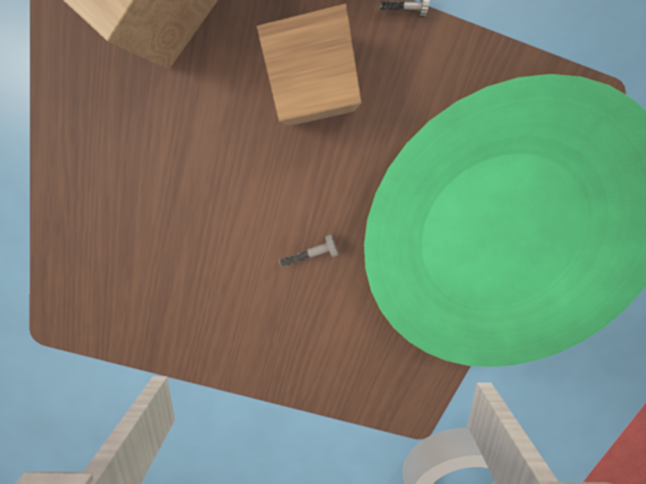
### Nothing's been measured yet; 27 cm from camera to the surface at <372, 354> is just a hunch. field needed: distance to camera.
23.4 cm.

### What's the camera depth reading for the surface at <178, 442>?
26.9 cm.

